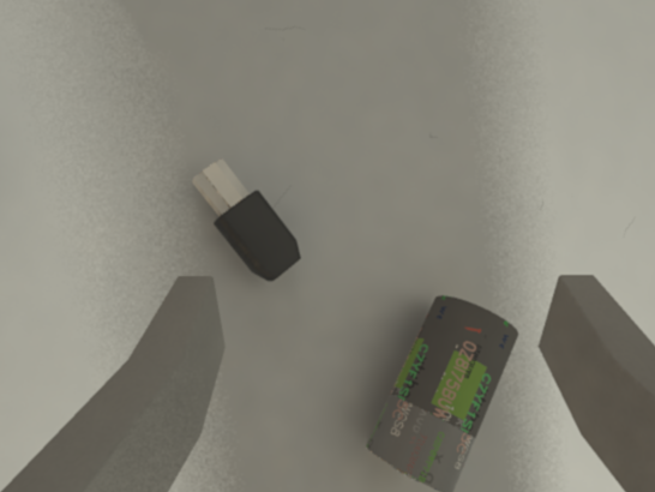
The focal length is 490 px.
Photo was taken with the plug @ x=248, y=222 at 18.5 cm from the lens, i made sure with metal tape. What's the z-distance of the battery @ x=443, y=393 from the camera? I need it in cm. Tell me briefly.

That's 18.5 cm.

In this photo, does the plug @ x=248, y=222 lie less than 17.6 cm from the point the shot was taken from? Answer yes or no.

No

